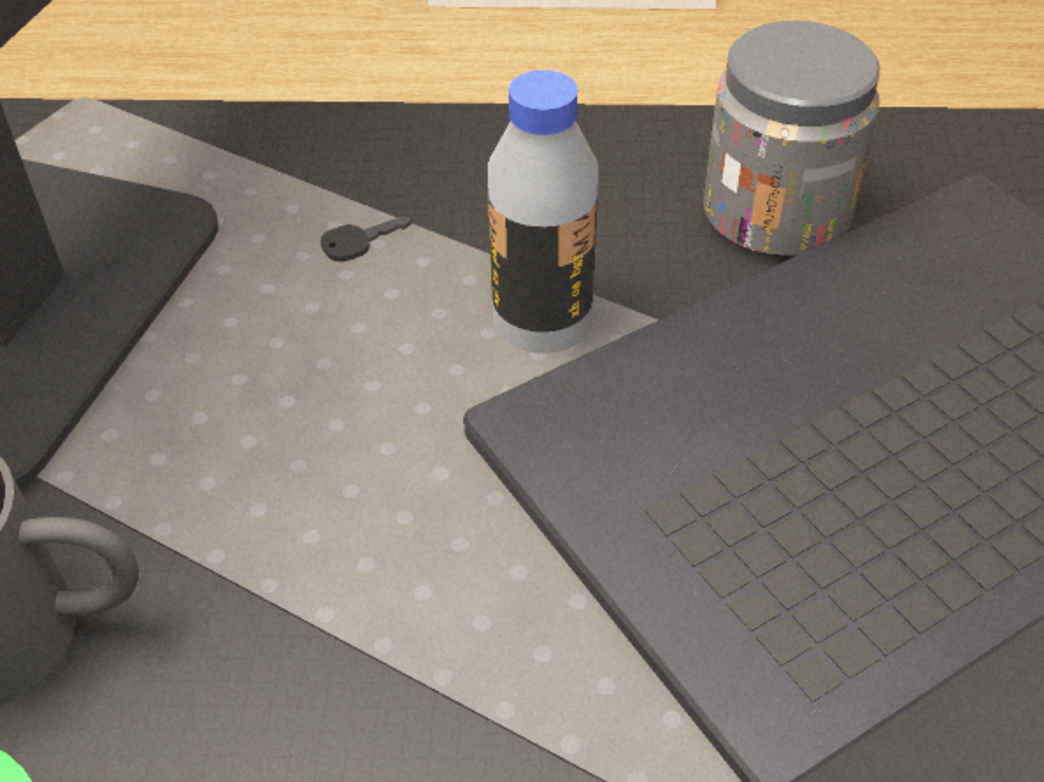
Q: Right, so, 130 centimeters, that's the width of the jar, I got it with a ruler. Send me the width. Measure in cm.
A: I think there's been a mix-up: it looks like 7.9 centimeters, not 130 centimeters.
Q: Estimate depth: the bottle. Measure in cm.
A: About 56.9 centimeters.
